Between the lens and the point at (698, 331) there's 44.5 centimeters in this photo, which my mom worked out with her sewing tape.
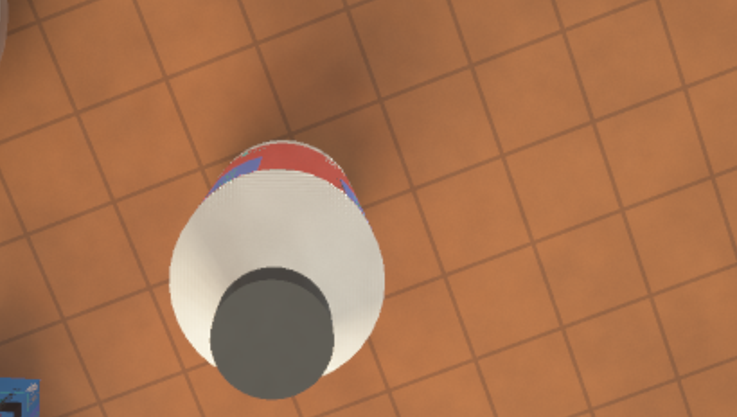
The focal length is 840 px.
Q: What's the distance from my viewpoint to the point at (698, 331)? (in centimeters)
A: 44.5 centimetres
